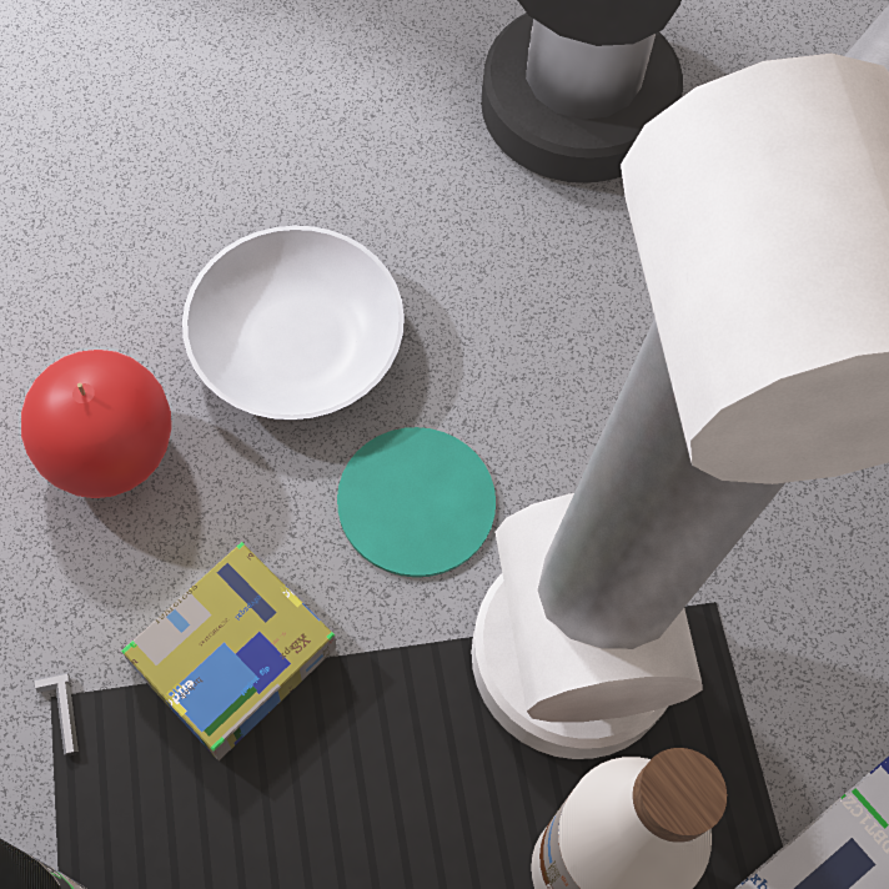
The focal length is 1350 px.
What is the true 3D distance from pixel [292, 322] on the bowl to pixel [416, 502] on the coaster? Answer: 13.9 cm
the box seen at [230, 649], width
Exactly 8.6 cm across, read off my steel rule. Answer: 8.6 cm
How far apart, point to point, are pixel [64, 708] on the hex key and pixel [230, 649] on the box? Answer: 9.5 cm
